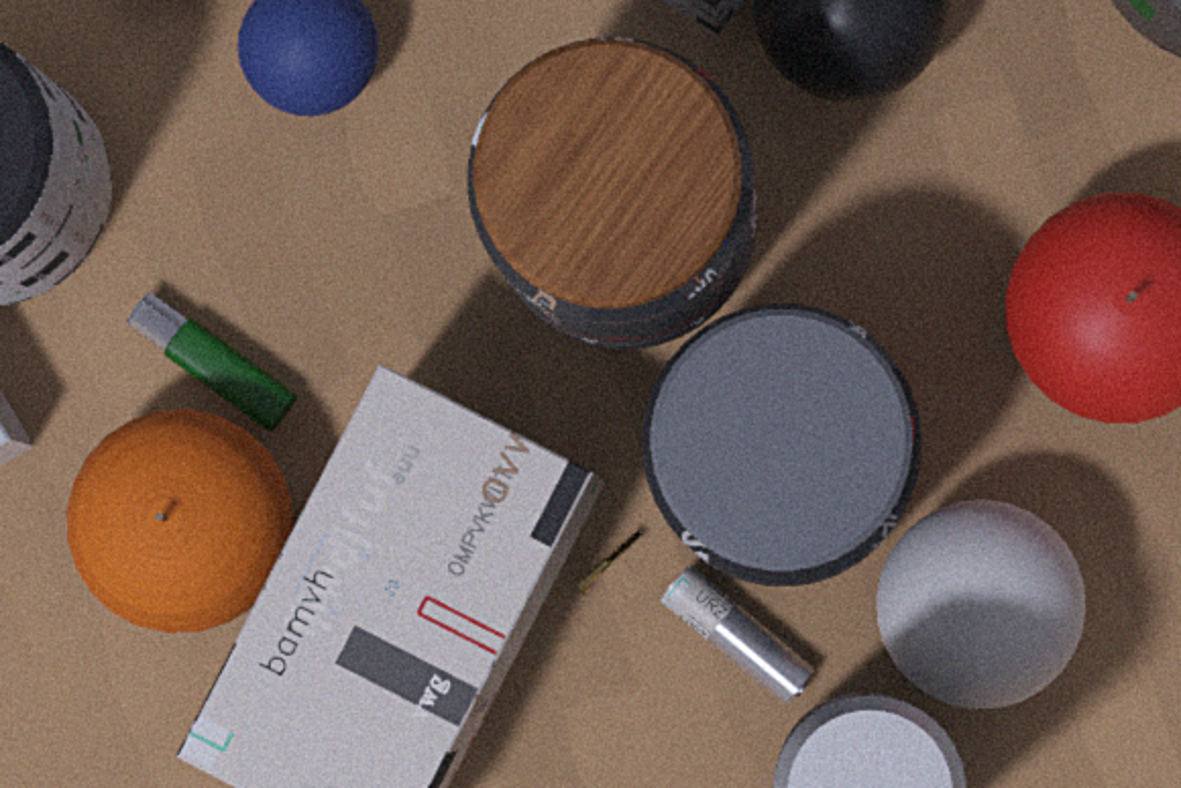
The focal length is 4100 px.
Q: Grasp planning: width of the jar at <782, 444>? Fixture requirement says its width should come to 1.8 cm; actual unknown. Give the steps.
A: Distance from the camera: about 117.5 cm
Opposite edges: (684, 541), (881, 344)
Apparent span = sqrt((881 - 684)^2 + (541 - 344)^2) = 279 px
Actual span = distance from the camera * apparent span / focal length = 117.5 * 279 / 4100 = 8.0 cm
